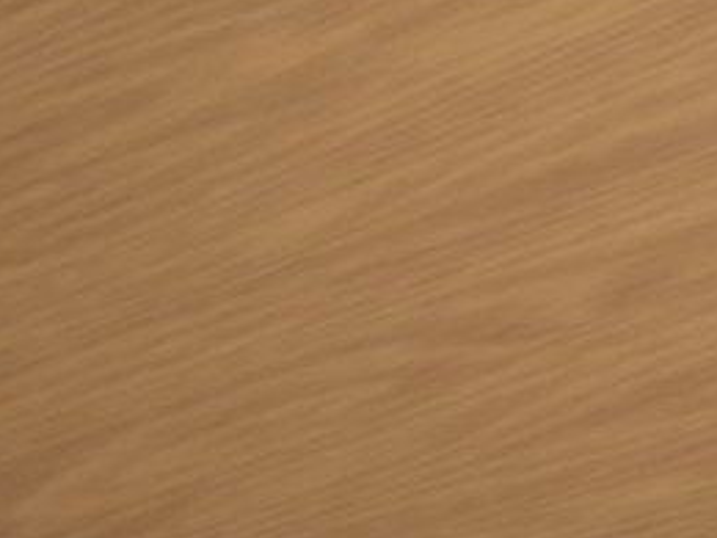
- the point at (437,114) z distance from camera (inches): 16.9
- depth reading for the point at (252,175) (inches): 17.9
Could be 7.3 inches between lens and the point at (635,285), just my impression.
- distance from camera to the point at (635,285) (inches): 18
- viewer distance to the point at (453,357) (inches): 19.2
